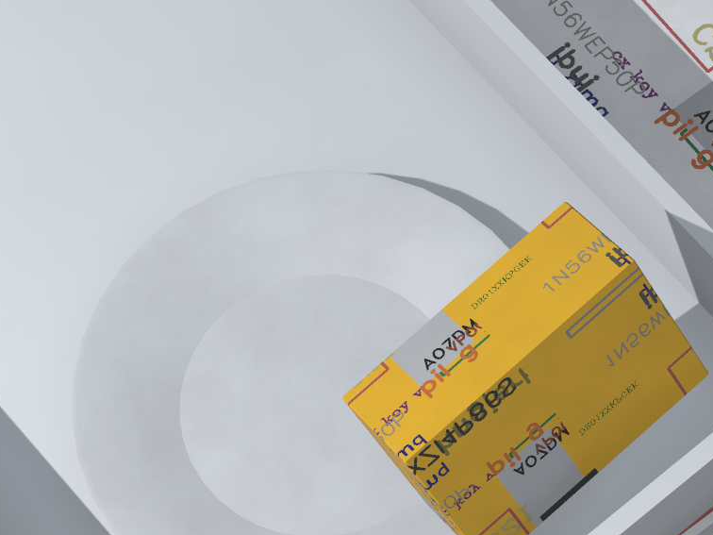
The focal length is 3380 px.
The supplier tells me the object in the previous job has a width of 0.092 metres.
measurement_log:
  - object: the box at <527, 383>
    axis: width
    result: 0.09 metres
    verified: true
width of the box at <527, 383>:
0.09 metres
